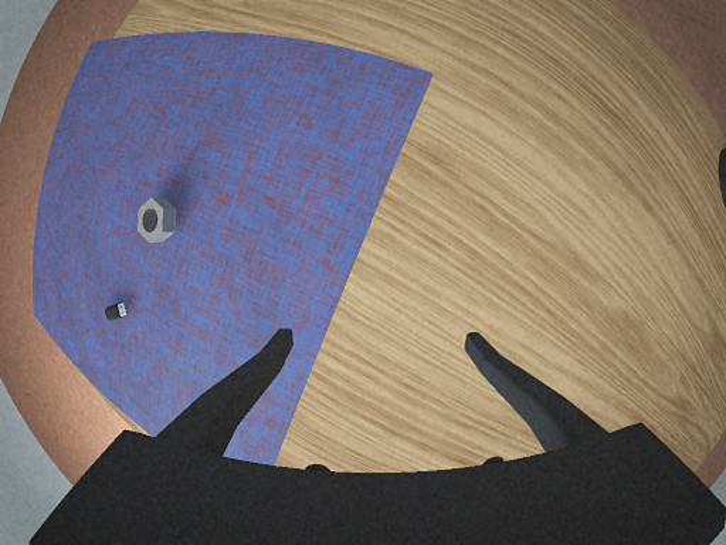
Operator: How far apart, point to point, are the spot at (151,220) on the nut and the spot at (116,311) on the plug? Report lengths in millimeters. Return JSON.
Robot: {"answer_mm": 105}
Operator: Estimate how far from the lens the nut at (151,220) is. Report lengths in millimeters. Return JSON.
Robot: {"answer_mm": 208}
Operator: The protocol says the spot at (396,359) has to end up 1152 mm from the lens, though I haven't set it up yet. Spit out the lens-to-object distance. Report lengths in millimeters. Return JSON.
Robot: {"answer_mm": 206}
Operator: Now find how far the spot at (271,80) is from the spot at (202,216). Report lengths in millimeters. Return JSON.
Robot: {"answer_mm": 120}
